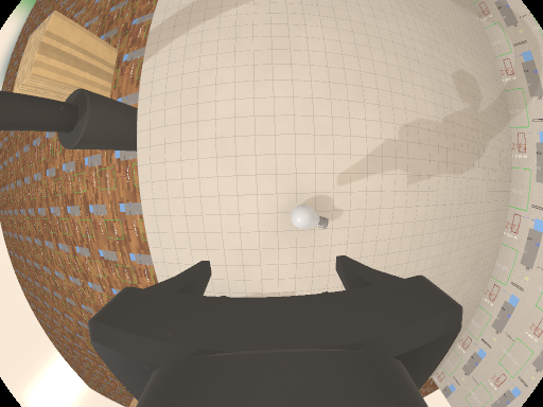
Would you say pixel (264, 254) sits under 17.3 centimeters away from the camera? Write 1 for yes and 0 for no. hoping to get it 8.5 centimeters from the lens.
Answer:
0
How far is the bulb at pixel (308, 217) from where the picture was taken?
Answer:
19 centimeters.
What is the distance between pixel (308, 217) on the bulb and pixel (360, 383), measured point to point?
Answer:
17.3 centimeters.
